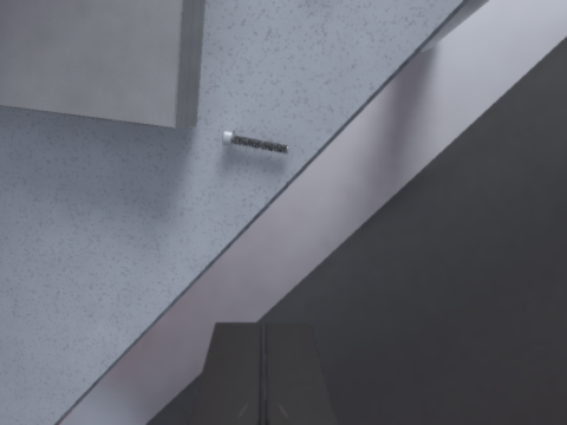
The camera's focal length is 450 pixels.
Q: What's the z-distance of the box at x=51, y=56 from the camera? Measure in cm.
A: 20.8
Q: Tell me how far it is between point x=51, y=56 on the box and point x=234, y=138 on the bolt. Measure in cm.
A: 9.5
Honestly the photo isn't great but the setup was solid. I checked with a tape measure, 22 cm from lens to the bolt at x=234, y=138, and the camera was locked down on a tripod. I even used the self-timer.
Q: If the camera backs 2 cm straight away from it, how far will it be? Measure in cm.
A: 24
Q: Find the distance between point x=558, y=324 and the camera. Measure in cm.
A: 33.2
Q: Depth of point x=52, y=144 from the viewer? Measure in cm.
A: 24.4
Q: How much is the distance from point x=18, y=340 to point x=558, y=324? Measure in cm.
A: 37.1
